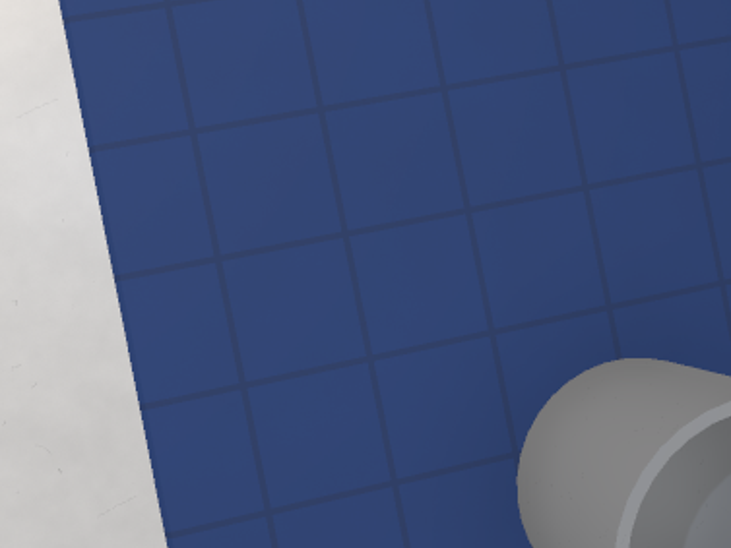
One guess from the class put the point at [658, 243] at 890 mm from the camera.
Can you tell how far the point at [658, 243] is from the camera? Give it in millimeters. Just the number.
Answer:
302
